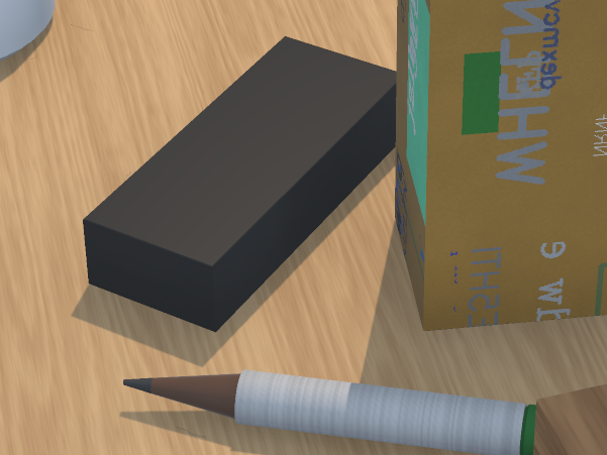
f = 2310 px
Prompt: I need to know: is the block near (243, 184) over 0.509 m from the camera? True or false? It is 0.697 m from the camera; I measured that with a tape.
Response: true

